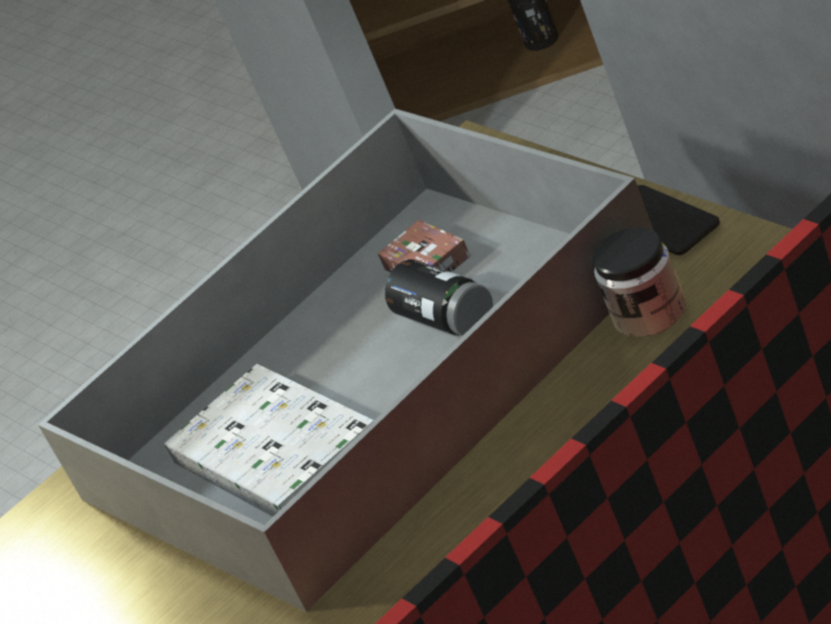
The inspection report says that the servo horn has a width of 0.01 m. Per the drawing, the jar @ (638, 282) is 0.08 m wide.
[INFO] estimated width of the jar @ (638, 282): 0.08 m.
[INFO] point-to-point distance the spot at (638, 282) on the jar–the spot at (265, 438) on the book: 0.44 m.
